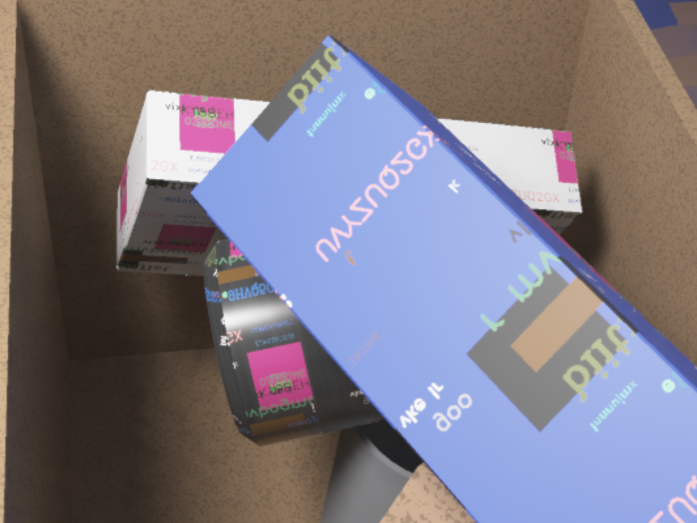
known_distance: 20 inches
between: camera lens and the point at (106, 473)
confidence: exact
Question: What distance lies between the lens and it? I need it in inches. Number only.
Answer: 20

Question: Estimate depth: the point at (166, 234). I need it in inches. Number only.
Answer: 17.2

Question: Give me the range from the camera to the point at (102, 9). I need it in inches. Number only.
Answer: 17.3

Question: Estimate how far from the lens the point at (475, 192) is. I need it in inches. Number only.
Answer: 12.2

